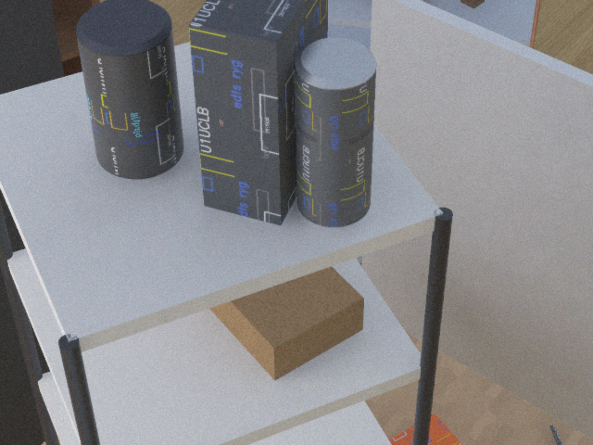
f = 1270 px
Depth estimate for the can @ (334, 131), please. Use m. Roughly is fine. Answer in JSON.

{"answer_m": 0.83}

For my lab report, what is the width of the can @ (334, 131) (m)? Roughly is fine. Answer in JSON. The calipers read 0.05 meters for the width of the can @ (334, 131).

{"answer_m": 0.05}

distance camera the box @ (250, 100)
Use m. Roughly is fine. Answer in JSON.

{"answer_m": 0.8}

